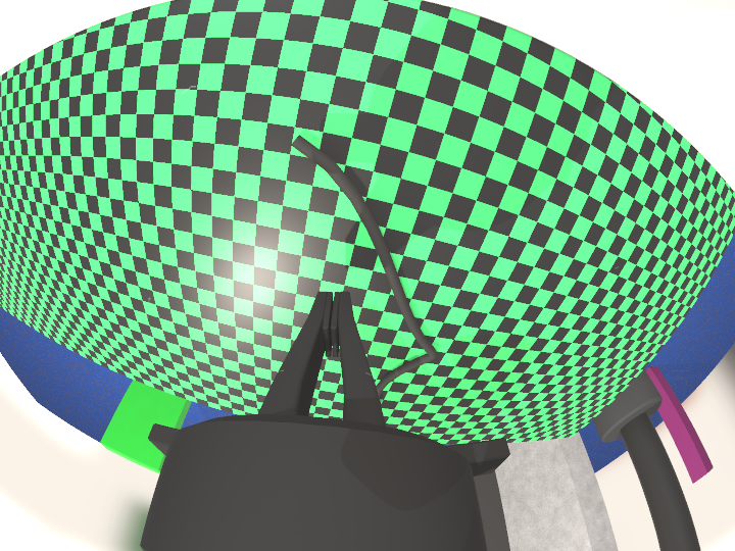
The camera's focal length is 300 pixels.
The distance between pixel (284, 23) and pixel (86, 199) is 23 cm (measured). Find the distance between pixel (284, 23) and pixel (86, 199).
23 cm

